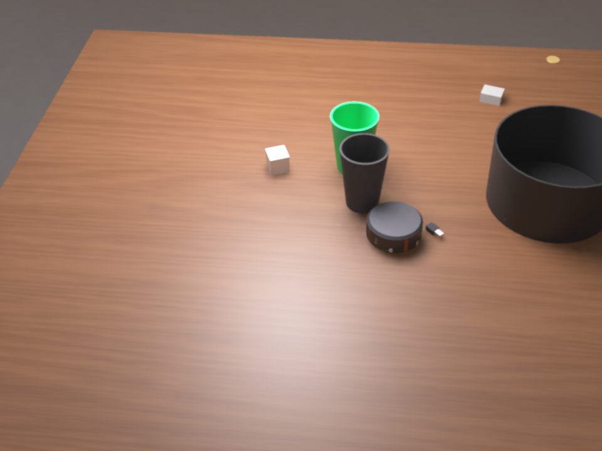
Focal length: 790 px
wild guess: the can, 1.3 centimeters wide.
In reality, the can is 8.3 centimeters wide.
